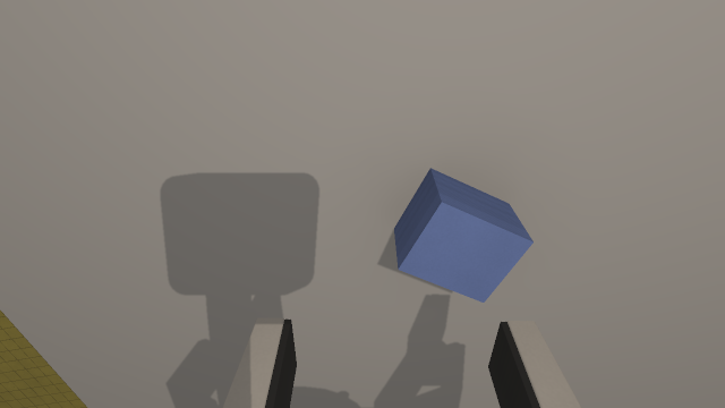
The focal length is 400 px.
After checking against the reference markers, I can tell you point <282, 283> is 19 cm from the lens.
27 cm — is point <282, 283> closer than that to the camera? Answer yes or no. yes
